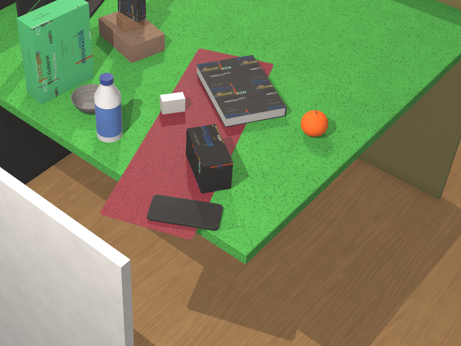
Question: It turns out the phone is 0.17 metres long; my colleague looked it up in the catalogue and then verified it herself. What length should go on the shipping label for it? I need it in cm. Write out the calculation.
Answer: Physical span = 17.0 cm, as given
There's nothing to calculate: the length is 17.0 cm.
